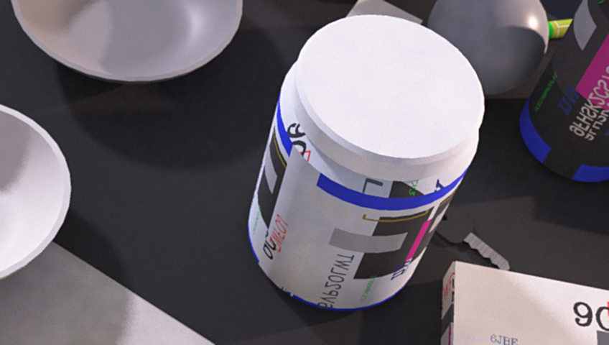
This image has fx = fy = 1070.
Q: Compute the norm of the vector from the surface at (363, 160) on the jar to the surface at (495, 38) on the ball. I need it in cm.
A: 17.5 cm
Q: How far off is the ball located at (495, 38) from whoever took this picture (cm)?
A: 56 cm
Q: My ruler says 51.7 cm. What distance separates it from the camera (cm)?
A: 51.7 cm
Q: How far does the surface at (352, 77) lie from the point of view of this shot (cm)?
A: 40.2 cm
